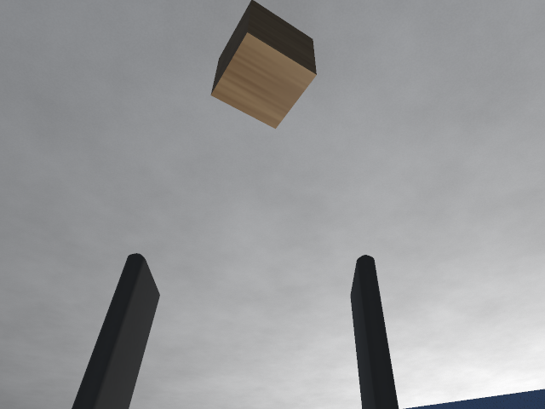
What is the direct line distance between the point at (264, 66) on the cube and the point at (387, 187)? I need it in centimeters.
12.9 cm

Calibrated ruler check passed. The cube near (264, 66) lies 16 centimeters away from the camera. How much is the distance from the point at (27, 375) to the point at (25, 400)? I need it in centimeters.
9.1 cm

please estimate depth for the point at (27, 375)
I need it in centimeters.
47.3 cm

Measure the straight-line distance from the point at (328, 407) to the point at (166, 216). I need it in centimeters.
41.8 cm

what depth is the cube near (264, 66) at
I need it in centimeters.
16 cm

